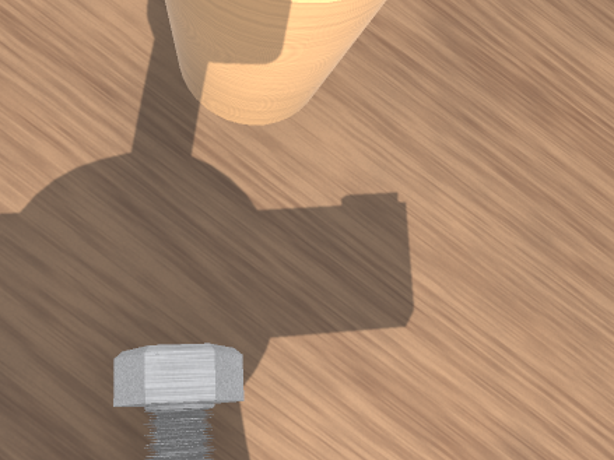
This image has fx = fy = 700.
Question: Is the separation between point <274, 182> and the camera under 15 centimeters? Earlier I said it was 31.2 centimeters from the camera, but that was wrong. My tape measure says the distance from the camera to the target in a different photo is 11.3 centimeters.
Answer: no

